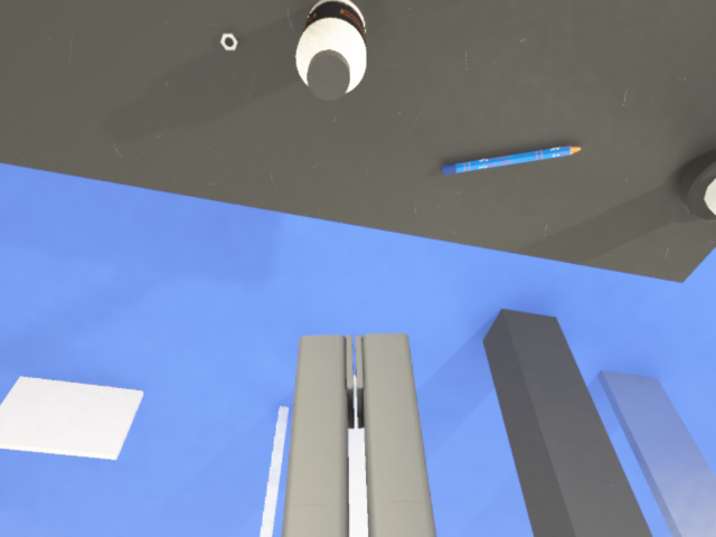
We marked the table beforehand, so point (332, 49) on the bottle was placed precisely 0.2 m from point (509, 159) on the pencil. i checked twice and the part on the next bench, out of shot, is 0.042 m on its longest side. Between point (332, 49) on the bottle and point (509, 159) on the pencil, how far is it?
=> Based on your figure, 0.2 m.
